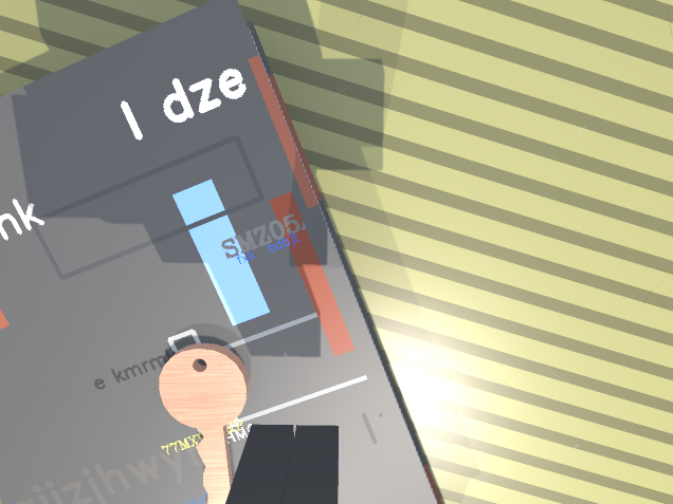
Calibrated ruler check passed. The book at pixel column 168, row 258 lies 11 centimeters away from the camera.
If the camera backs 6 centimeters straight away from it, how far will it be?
17 centimeters.
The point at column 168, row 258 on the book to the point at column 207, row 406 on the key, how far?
4.3 centimeters.
